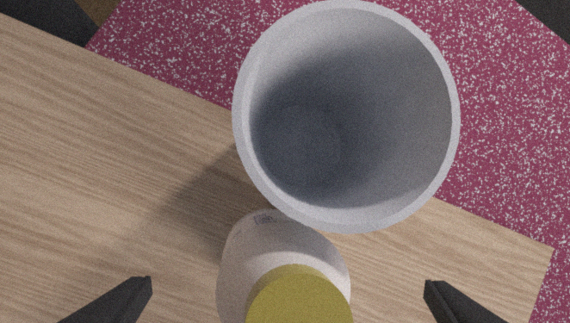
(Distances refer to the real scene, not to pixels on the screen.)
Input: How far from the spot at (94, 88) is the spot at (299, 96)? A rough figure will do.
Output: Around 11 cm, point to point.
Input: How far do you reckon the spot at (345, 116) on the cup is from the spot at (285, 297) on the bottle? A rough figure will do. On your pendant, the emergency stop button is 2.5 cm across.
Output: Just about 12 cm.
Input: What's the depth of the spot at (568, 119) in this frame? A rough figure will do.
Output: Around 25 cm.
